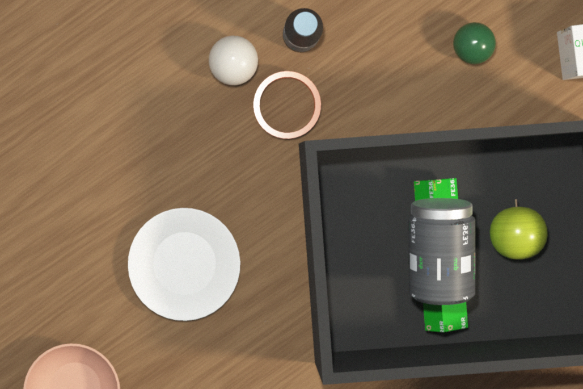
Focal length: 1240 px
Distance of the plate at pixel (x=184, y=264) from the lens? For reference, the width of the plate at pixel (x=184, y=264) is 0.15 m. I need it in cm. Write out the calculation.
Real span = 15.0 cm (given)
Opposite edges: (128, 264), (239, 264)
Span in pixels = 239 - 128 = 111 px
Depth = focal length × real span / span in pixels = 1240 × 15.0 / 111 = 167.6 cm
